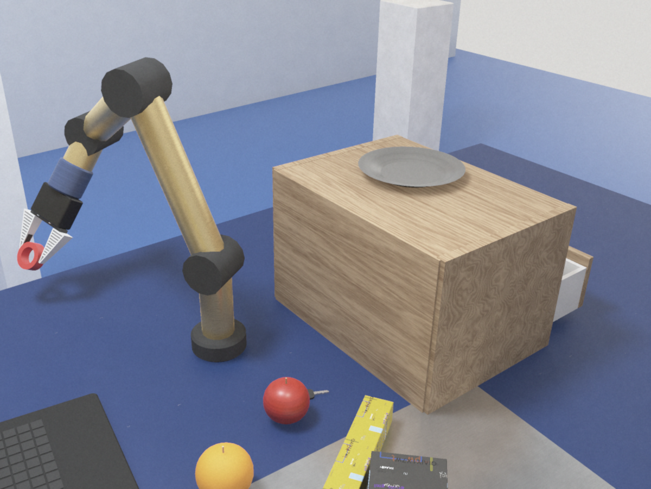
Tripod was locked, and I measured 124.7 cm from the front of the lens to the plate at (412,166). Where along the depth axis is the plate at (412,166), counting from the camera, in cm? 124.7
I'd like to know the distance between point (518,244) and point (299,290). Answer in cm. 41.6
